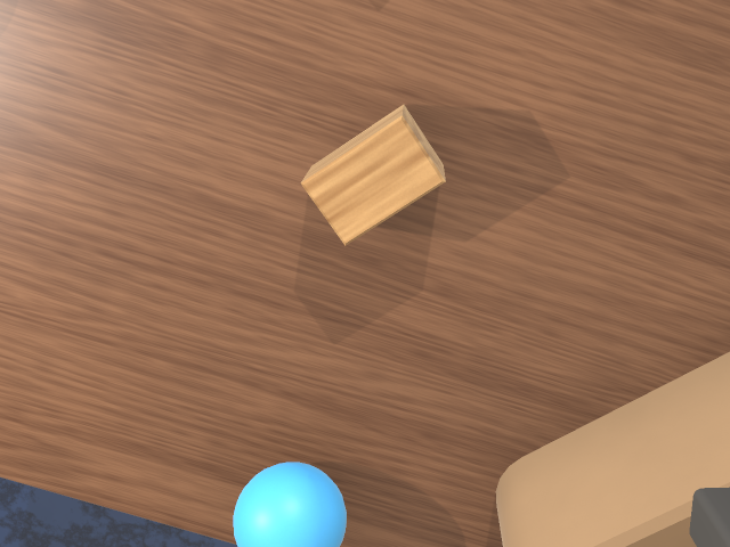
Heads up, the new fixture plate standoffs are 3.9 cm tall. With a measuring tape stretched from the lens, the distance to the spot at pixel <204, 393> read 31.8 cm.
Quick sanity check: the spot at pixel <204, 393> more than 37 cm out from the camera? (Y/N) N
